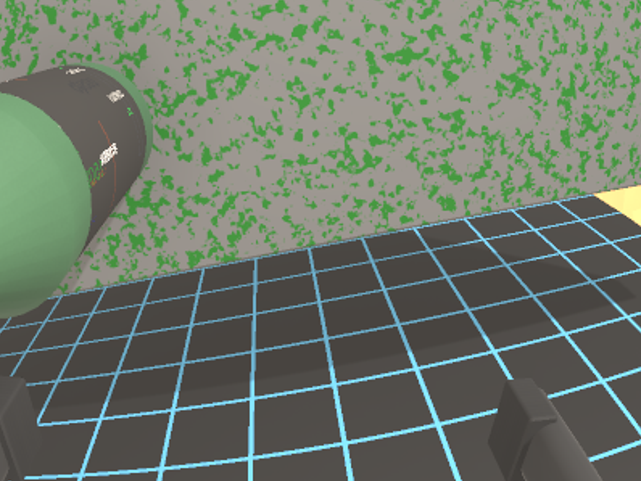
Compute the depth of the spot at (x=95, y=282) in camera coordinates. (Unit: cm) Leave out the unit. 23.9
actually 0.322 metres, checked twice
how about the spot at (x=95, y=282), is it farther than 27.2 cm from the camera yes
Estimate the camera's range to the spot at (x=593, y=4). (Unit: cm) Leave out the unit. 28.2
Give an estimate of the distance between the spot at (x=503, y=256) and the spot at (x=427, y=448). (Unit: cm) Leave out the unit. 32.8
